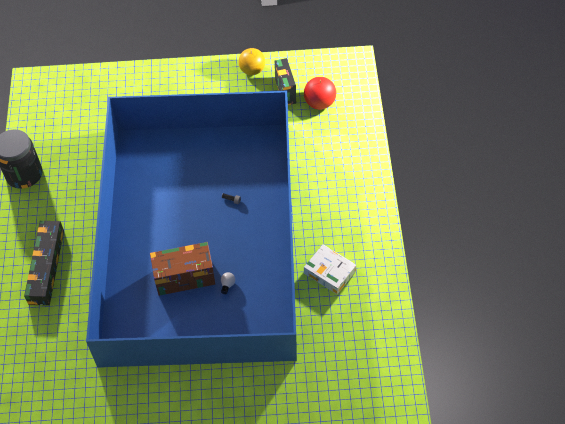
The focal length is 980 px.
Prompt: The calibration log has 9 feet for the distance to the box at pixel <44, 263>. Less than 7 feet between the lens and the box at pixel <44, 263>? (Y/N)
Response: N.

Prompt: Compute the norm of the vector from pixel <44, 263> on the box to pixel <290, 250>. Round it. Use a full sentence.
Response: The vector from pixel <44, 263> on the box to pixel <290, 250> has a length of 2 feet.

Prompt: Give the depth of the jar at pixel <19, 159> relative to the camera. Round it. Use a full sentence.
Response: In camera coordinates, the jar at pixel <19, 159> has a depth of 9 feet.

